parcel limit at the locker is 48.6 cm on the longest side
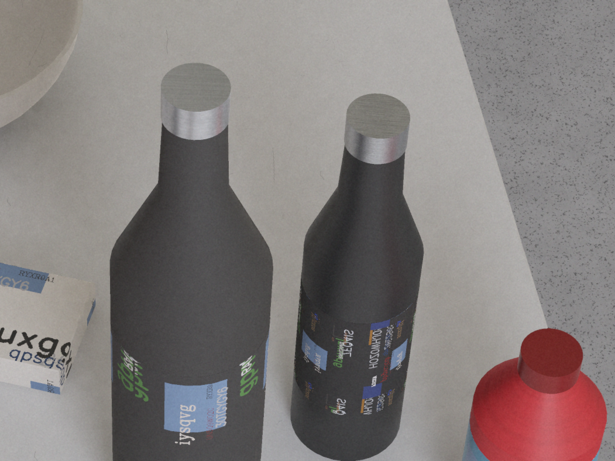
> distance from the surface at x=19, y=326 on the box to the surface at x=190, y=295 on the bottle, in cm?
24
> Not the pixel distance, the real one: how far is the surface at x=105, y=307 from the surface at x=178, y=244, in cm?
27.3
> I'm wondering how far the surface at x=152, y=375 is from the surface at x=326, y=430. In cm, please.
16.5
